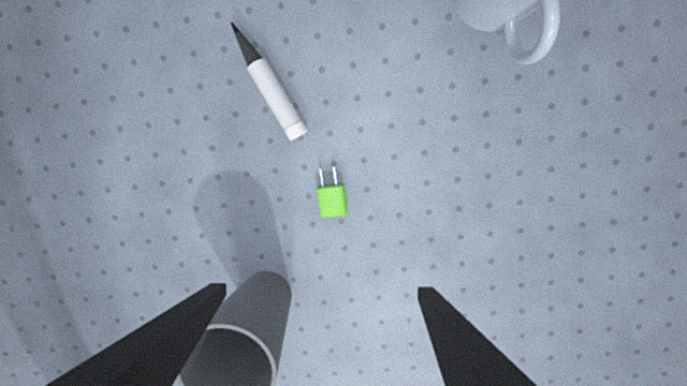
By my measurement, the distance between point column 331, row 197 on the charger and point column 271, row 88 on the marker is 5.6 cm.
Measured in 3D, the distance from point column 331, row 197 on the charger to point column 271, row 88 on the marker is 5.6 cm.
